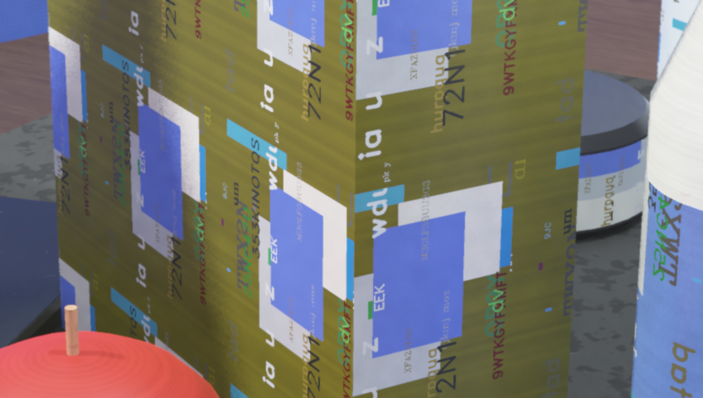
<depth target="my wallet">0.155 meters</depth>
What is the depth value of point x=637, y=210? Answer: 0.667 meters.
